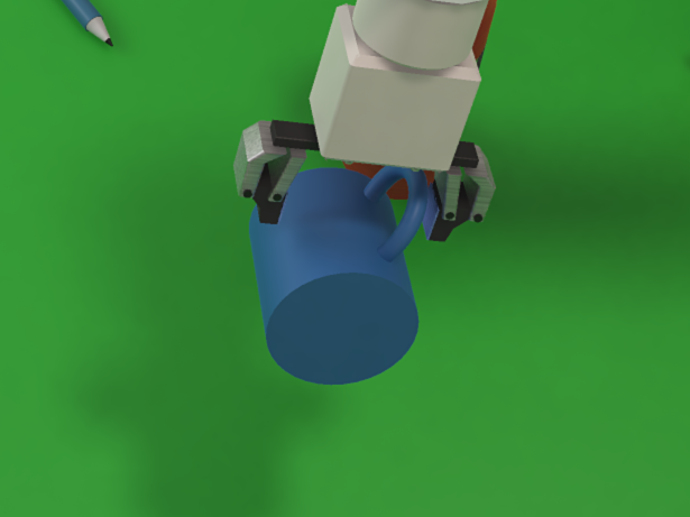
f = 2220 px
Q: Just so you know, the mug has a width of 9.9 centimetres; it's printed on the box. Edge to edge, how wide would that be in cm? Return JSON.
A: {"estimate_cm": 9.9}
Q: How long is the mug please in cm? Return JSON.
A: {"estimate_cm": 14}
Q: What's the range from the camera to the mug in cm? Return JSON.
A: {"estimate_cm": 138.4}
